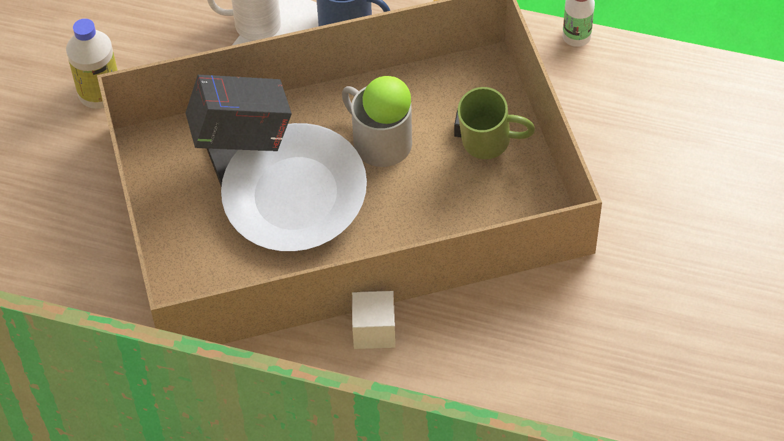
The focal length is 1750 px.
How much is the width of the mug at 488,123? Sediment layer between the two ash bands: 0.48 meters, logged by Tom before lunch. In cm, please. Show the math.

Depth ≈ 241.6 cm
Edges: (460, 100), (508, 144)
Size in the image = √((508 - 460)² + (144 - 100)²) = 65 px
Actual size = depth × size in the image / focal length = 241.6 × 65 / 1750 = 9.0 cm
